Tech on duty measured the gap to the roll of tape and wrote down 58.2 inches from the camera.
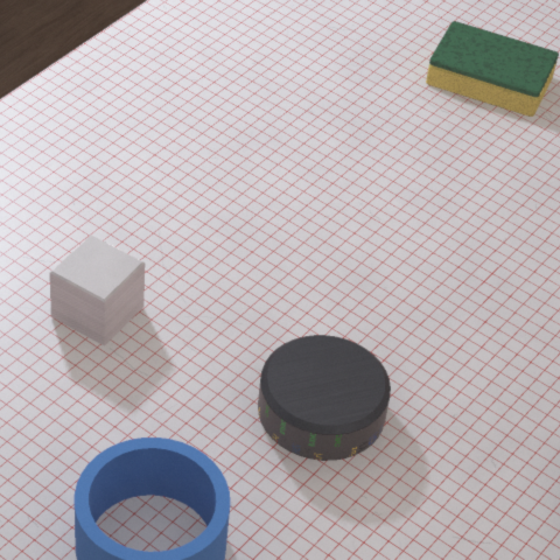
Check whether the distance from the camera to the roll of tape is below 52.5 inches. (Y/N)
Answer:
N
